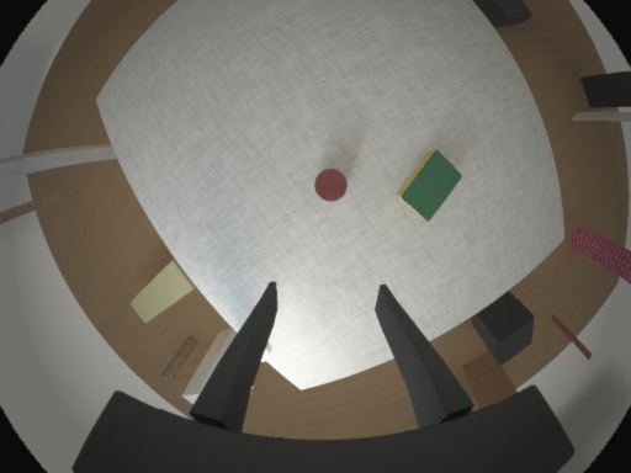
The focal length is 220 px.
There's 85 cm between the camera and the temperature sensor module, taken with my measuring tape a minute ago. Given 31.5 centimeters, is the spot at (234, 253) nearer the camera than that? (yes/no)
No

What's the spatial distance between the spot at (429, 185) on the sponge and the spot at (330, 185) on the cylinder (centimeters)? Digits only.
17.8

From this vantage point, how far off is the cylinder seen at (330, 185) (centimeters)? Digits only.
36.2

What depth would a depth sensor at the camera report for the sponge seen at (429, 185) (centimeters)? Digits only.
35.4

